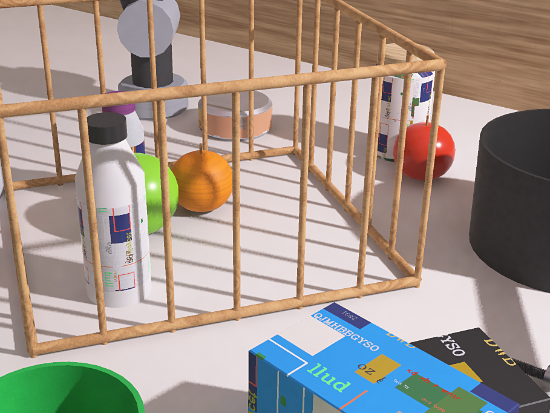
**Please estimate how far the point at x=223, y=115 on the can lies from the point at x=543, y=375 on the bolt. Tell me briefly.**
Roughly 47.5 cm.

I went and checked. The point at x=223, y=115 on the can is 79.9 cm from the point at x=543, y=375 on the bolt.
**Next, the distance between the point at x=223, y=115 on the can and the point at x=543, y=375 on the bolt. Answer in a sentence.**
The answer is 79.9 cm.

